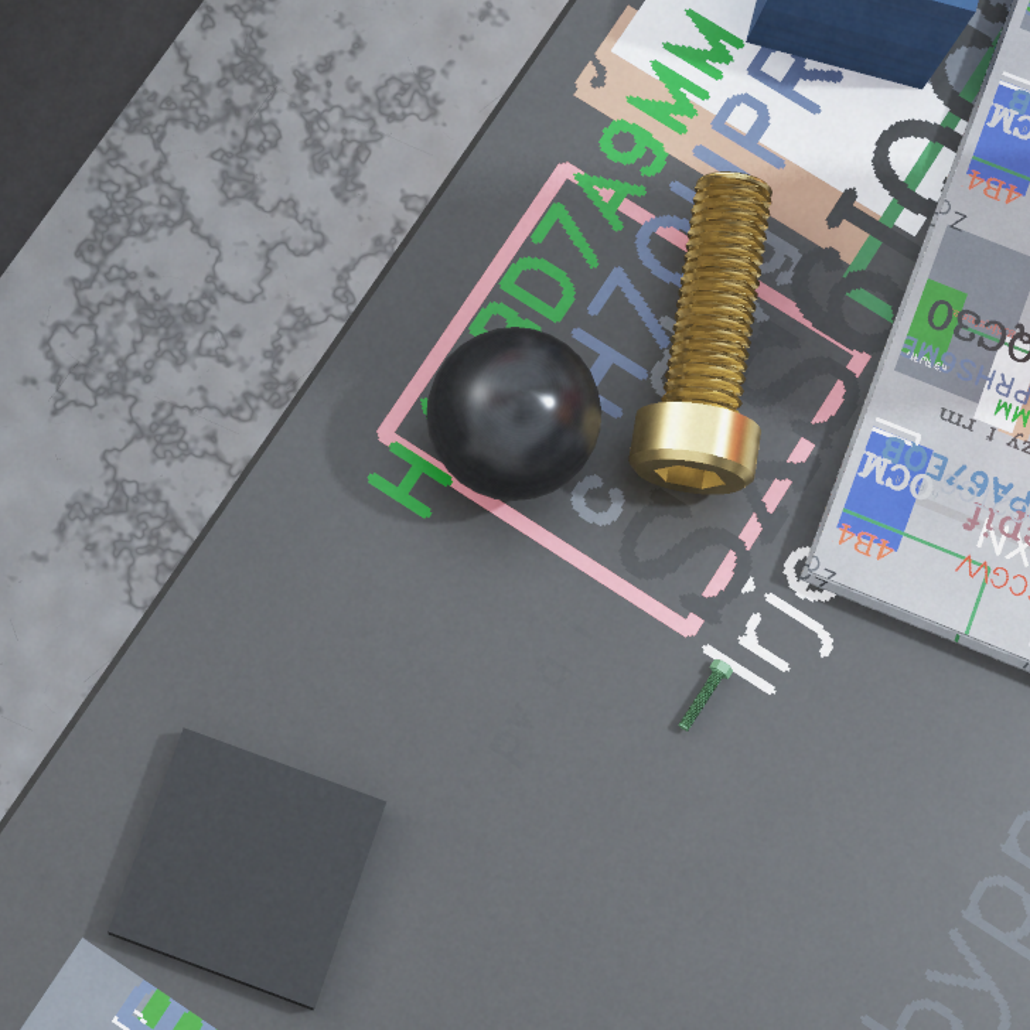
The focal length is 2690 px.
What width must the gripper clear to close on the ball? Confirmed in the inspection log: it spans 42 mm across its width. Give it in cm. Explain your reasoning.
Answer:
True span ≈ 4.2 cm (your figure)
Answer: 4.2 cm
